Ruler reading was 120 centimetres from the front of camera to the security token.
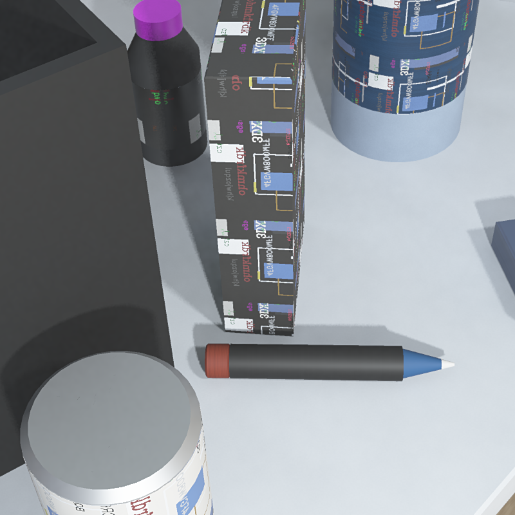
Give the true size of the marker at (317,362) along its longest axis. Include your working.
Distance ≈ 51.9 cm
Edges: (204, 360), (454, 364)
Span in pixels = √((454 - 204)² + (364 - 360)²) = 250 px
Focal length ≈ 970 px
True span = distance × span in pixels / focal length = 51.9 × 250 / 970 = 13.4 cm
